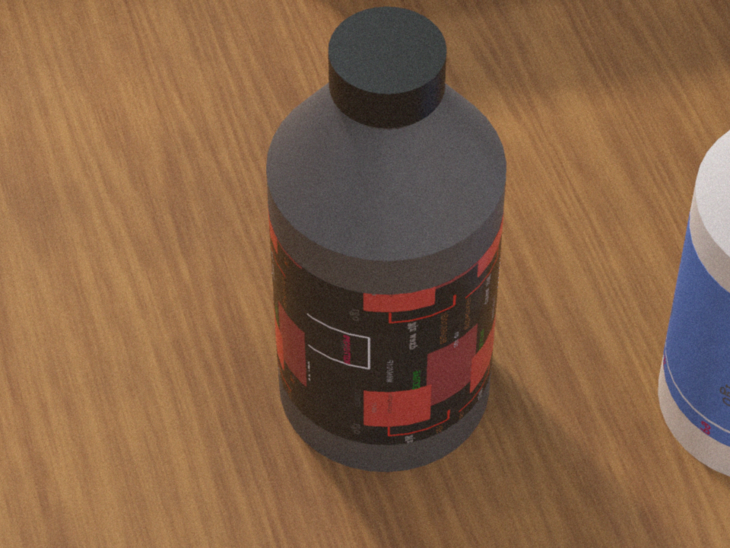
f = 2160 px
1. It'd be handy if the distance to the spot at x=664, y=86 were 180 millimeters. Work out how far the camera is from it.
738 millimeters
